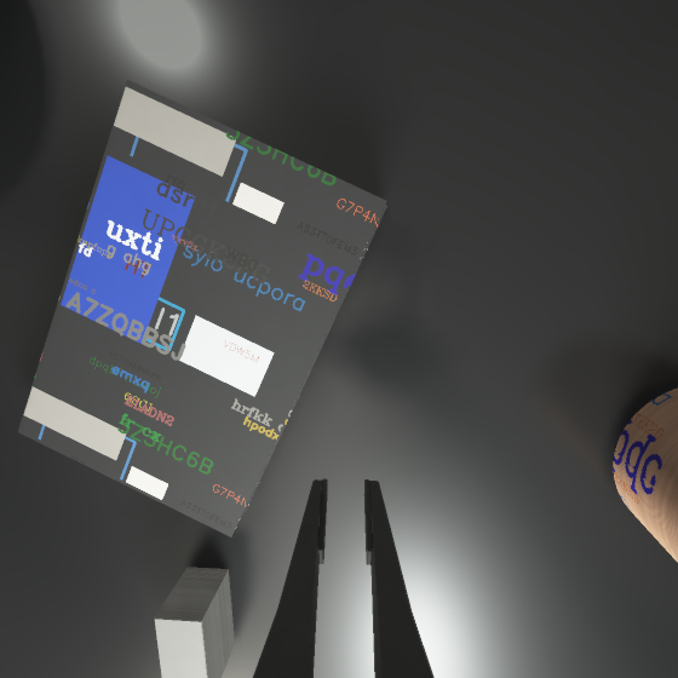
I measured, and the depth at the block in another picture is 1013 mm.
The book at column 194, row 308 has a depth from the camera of 201 mm.
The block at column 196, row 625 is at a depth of 214 mm.
